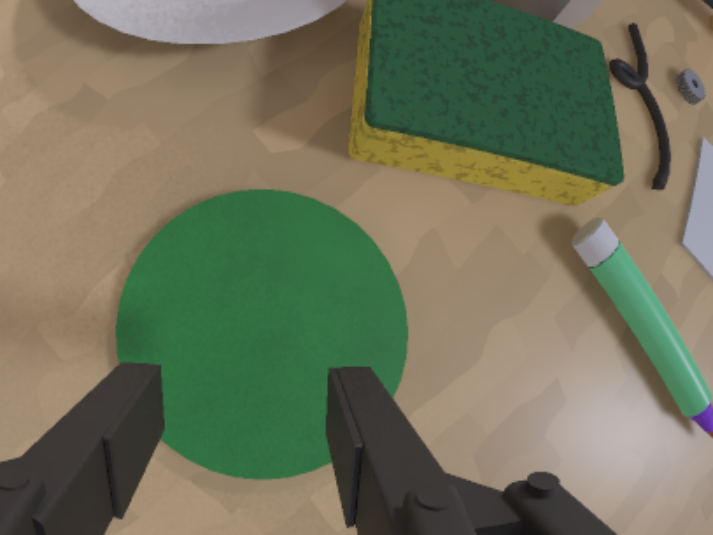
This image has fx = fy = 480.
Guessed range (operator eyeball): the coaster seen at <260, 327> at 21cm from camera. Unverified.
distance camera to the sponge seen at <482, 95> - 16.1cm
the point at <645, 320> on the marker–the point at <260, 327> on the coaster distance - 16.1cm
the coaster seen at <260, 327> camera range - 16cm
